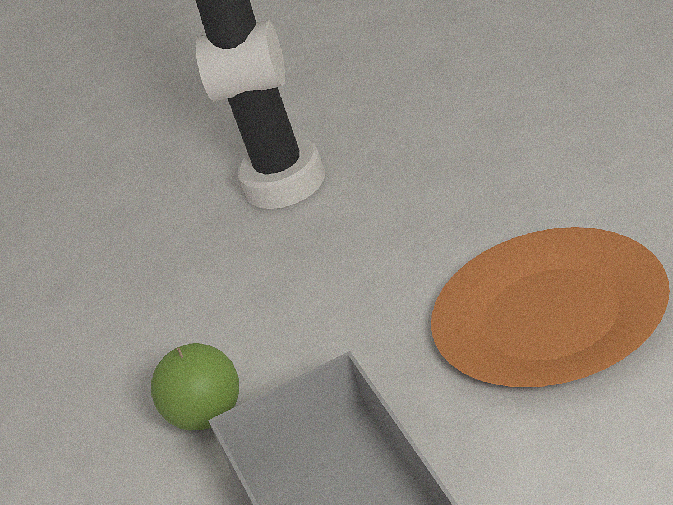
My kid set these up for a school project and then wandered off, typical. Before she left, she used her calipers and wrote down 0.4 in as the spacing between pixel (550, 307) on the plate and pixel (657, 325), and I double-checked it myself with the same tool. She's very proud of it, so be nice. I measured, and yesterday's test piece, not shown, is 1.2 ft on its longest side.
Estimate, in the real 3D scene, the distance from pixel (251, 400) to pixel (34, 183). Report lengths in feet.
Approximately 2 ft.

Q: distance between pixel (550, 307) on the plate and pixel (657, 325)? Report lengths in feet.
Roughly 0.4 ft. The 0.4 in figure must have the wrong number or unit.

